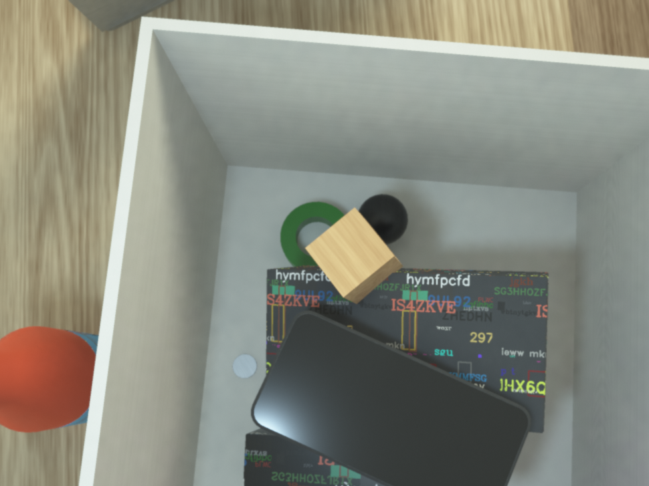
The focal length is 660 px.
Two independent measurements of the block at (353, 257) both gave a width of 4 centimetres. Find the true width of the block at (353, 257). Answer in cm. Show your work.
Physical span ≈ 4.0 cm (as stated)
So the width is 4.0 cm.
